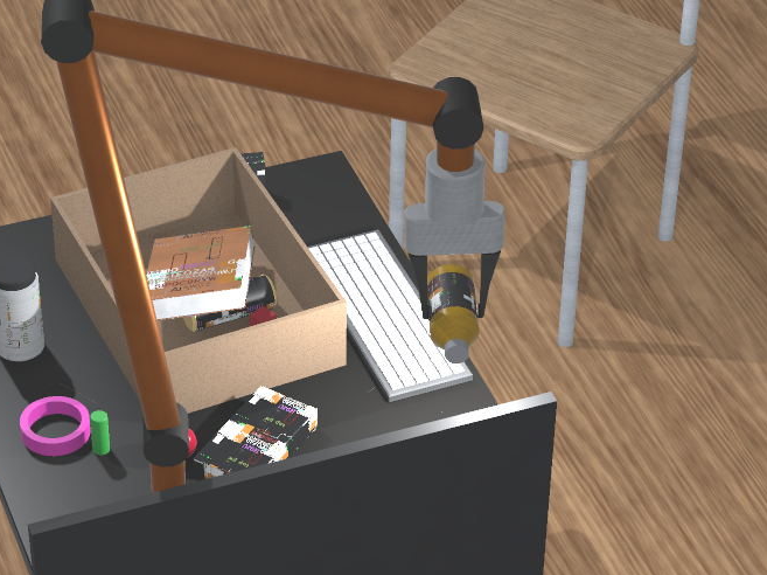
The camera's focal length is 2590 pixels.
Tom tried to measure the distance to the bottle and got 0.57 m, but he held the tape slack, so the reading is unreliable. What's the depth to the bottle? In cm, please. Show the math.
Real size ≈ 6.0 cm
Opposite edges: (429, 316), (477, 311)
Apparent size = √((477 - 429)² + (316 - 311)²) = 48 px
Depth = focal length × real size / apparent size = 2590 × 6.0 / 48 = 323.8 cm
